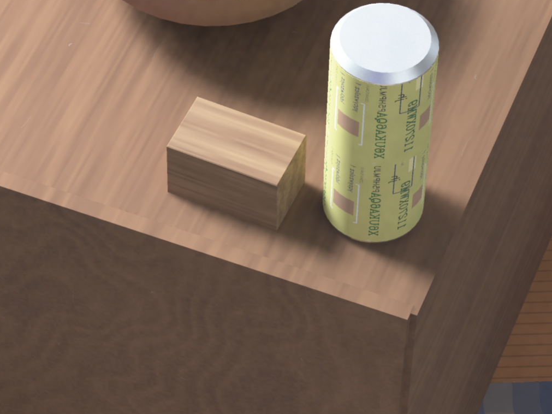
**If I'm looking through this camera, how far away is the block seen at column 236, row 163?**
About 137 cm

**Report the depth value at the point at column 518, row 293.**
About 173 cm

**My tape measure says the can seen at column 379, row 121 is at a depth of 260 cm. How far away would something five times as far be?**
1300 cm

